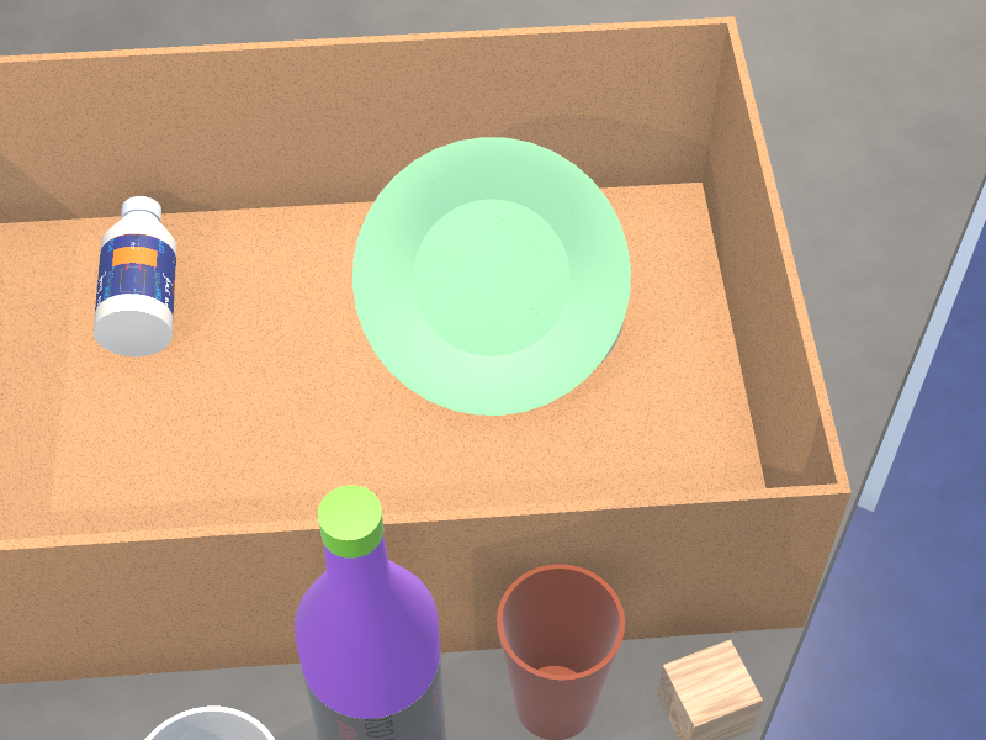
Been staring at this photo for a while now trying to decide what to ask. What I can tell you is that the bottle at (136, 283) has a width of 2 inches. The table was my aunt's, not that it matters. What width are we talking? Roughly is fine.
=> 2 inches
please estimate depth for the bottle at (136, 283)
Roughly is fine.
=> 42 inches
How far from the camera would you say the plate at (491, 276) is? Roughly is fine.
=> 42 inches
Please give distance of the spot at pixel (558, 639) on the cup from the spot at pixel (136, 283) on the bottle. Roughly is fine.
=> 15 inches
